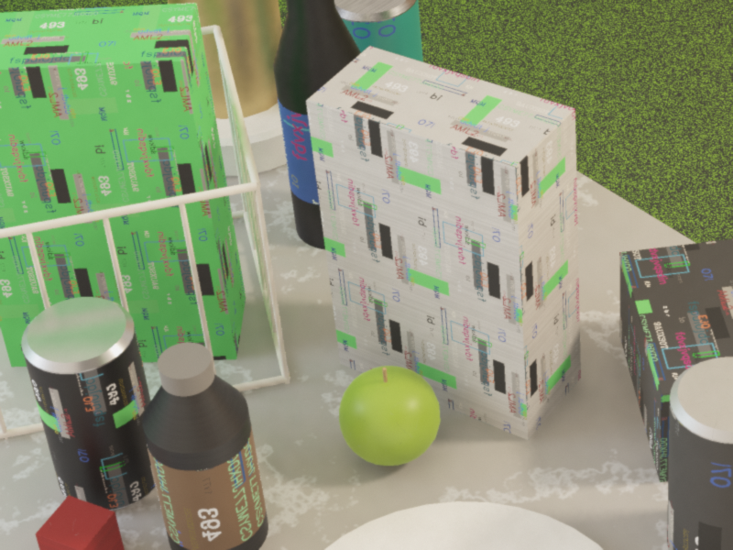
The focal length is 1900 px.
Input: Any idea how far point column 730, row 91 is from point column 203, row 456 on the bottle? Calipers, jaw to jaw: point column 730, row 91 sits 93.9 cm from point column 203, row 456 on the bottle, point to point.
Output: 93.9 cm
